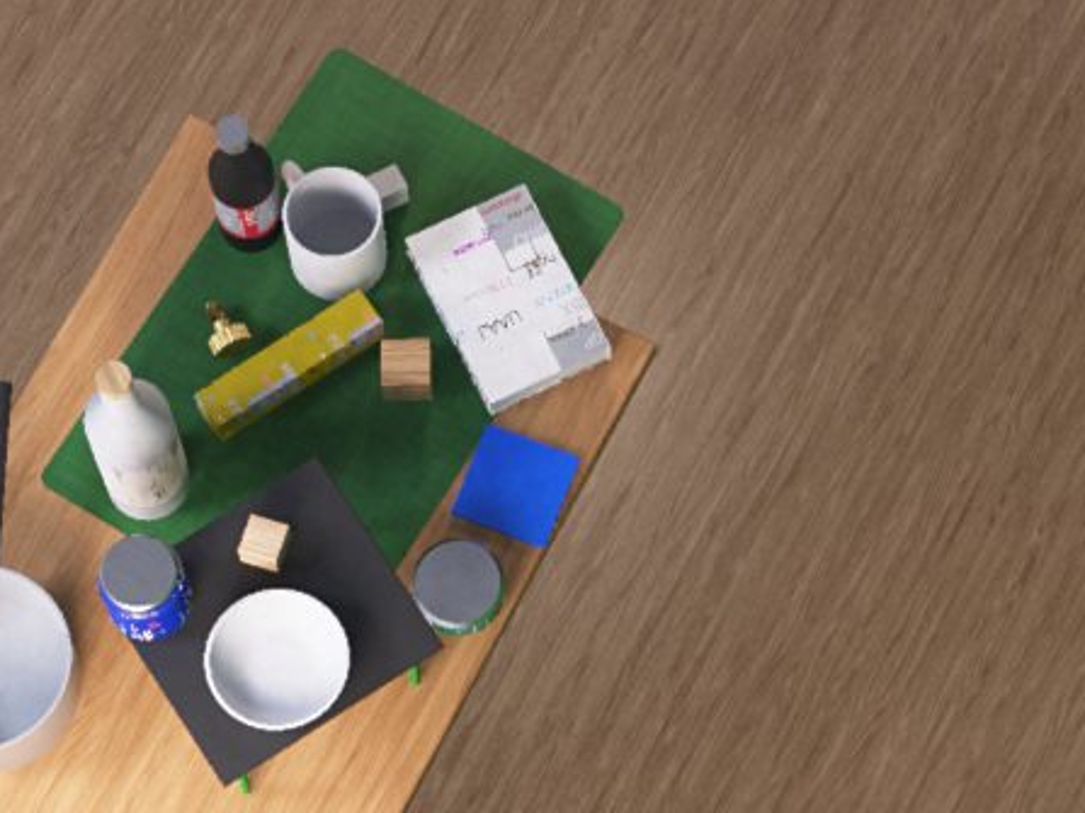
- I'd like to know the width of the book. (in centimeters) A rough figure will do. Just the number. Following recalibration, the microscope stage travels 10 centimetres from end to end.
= 13
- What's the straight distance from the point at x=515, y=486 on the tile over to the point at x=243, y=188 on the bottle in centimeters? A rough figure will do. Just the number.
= 37
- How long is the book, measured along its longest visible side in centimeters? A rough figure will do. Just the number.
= 18
